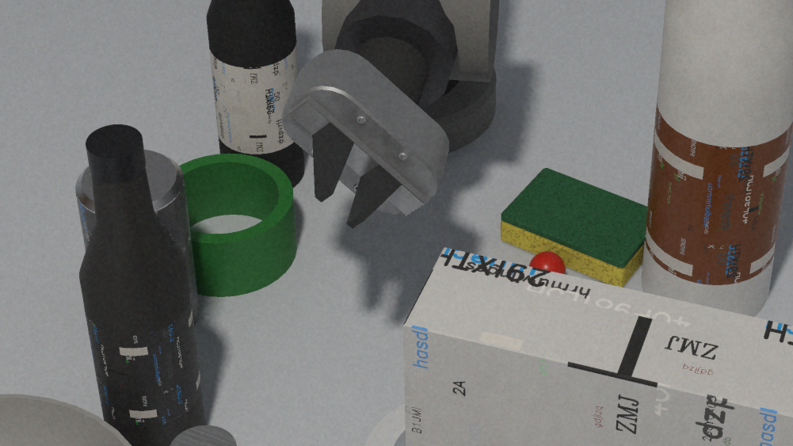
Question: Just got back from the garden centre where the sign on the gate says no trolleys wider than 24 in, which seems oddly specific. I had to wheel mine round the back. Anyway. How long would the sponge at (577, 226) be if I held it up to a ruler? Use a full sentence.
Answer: The longest visible dimension of the sponge at (577, 226) is 3.9 in.

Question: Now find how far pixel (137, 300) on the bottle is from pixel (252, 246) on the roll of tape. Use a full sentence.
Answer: Between pixel (252, 246) on the roll of tape and pixel (137, 300) on the bottle, the distance is 7.6 in.

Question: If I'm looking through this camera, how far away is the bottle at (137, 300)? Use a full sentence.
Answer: Along the camera's viewing axis, the bottle at (137, 300) is 39.1 in out.

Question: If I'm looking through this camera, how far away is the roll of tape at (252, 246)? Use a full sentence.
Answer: The roll of tape at (252, 246) sits 46.6 in from the camera.

